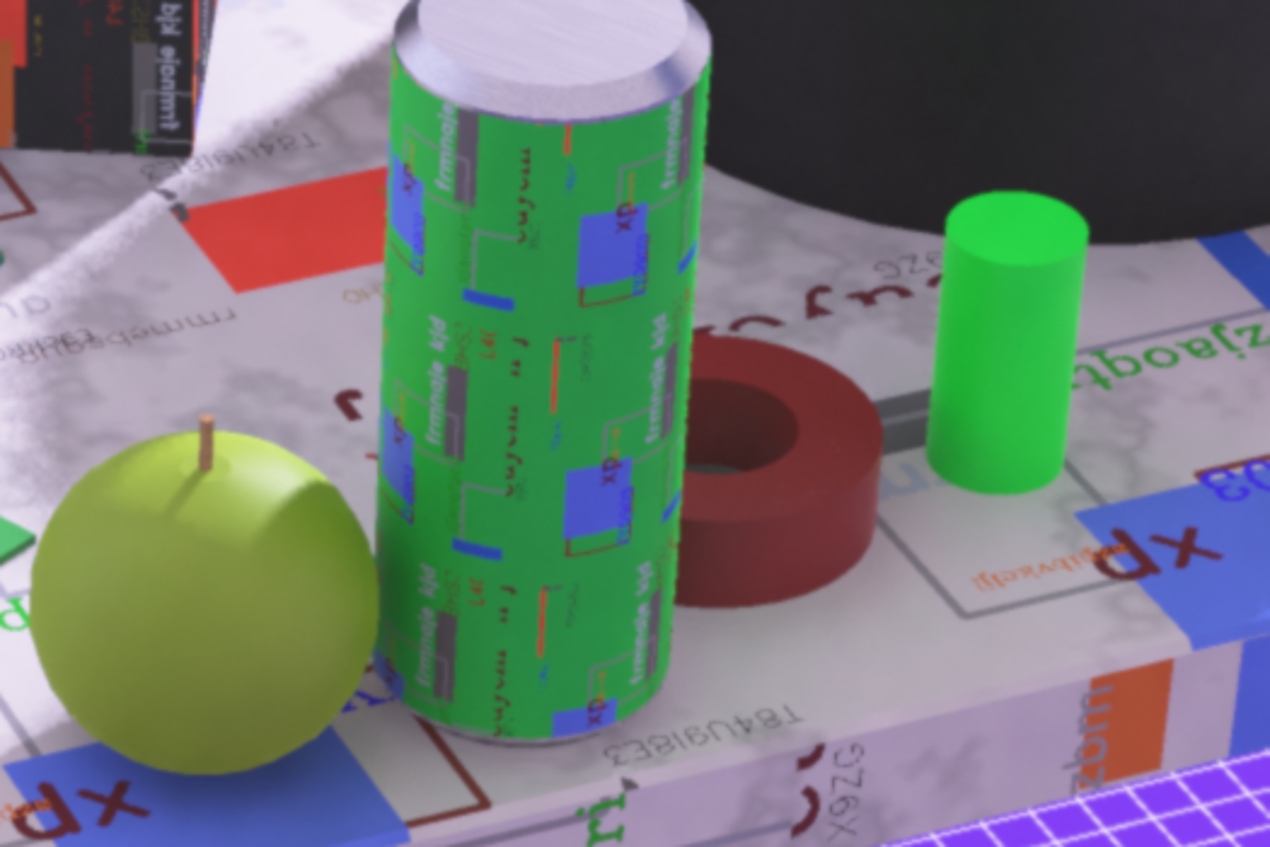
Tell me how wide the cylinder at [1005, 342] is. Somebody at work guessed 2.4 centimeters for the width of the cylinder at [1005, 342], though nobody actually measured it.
Around 2.5 centimeters
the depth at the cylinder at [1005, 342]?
Around 124.9 centimeters
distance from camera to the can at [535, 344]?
Around 115 centimeters
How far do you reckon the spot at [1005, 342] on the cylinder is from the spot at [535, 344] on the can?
Around 13.6 centimeters
